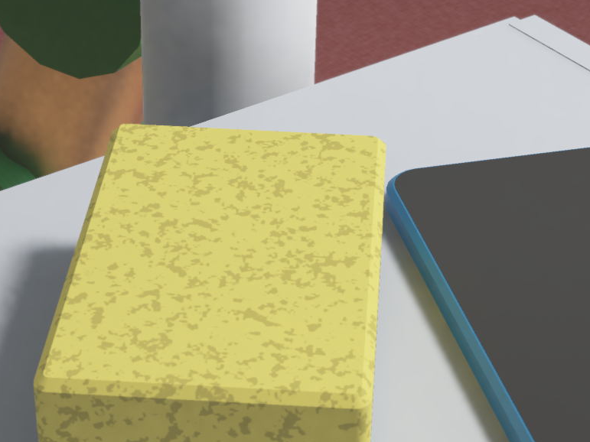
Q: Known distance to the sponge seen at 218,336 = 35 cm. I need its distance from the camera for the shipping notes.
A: 35 cm
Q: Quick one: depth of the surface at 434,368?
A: 40.1 cm
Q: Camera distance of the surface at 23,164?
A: 82 cm
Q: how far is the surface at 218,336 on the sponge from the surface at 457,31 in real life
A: 278 cm
